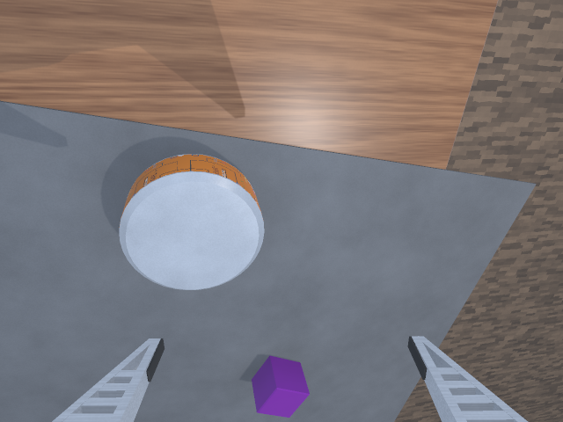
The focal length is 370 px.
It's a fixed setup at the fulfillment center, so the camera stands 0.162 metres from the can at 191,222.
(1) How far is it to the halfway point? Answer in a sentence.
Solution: Going by the figure you gave, it's 0.081 metres.
